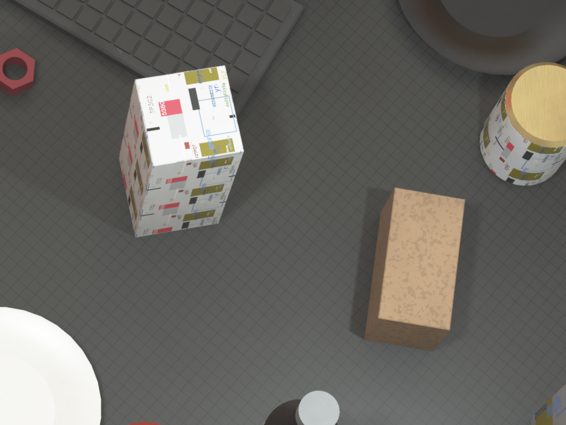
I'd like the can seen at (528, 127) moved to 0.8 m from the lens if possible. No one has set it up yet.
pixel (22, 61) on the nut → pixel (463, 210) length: 0.4 m
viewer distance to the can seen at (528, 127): 2 m
